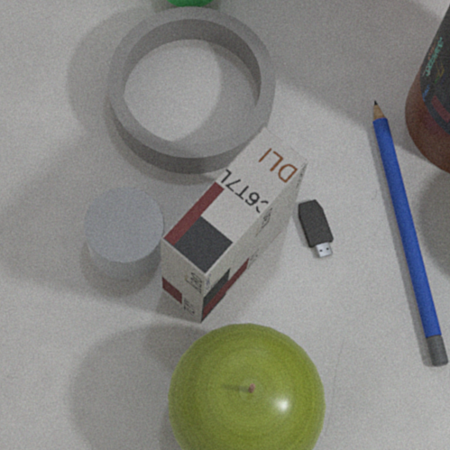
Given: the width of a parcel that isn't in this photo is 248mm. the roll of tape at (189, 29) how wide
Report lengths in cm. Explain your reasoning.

Distance ~ 57.0 cm
Endpoints: (108, 90), (274, 90)
Size in pixels = 274 - 108 = 166 px
Focal length ~ 1050 px
Real size = distance * size in pixels / focal length = 57.0 * 166 / 1050 = 9.0 cm
